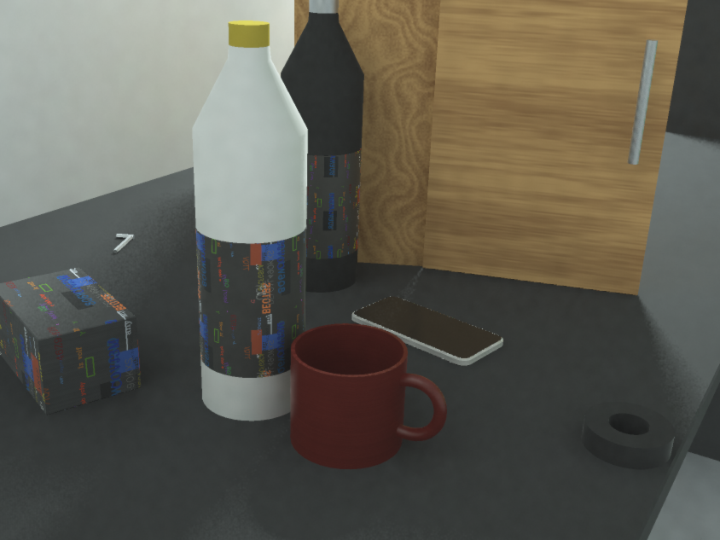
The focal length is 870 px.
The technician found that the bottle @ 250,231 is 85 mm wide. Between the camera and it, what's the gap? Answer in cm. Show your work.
True size = 8.5 cm (from the question)
Edge pixels: (195, 220), (305, 220)
Size in pixels = 305 - 195 = 110 px
Distance = focal length * true size / size in pixels = 870 * 8.5 / 110 = 67.2 cm
